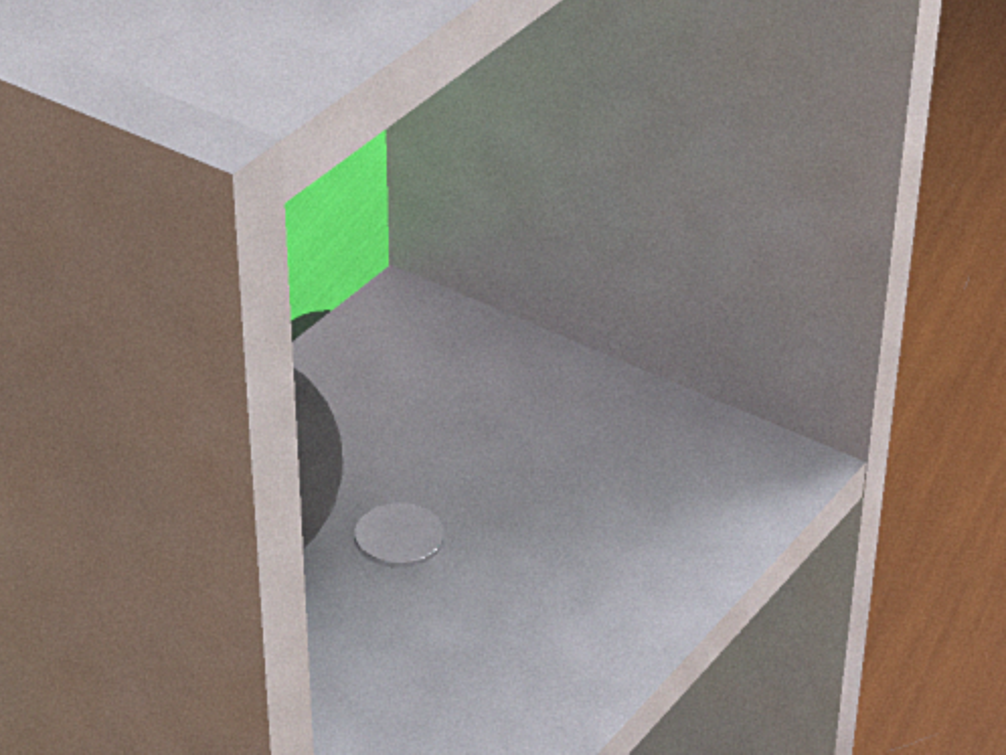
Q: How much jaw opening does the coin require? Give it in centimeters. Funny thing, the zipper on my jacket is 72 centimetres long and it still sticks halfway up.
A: 2.3 centimetres
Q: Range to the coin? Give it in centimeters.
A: 65.3 centimetres
